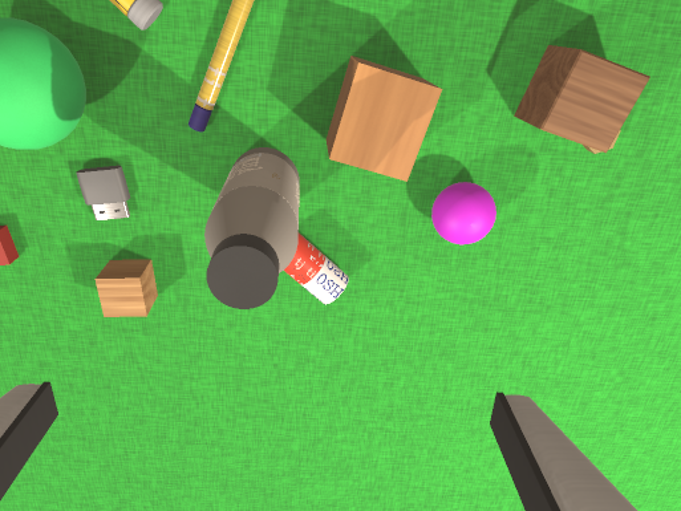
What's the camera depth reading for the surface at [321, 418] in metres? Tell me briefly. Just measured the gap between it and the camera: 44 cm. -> It's 0.44m.
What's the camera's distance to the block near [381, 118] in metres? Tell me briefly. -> It's 0.289m away.
